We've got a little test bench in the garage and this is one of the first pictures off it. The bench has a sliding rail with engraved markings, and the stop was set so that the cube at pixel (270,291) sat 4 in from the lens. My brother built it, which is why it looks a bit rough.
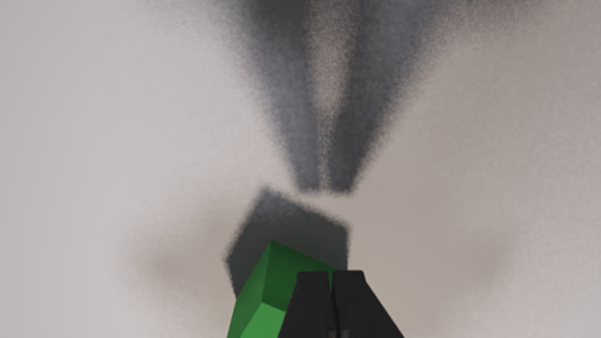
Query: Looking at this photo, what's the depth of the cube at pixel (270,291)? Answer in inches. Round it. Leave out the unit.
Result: 4
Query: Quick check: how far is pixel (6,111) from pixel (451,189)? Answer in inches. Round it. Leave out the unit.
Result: 5
